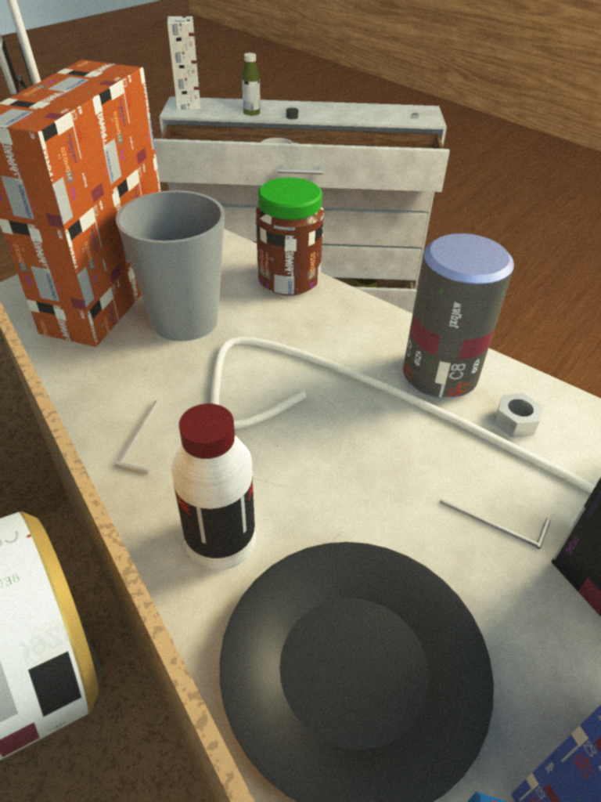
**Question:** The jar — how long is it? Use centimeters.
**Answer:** Maybe 11.1 centimeters.

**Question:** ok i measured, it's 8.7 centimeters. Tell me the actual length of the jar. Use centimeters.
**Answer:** 8.7 centimeters end to end.

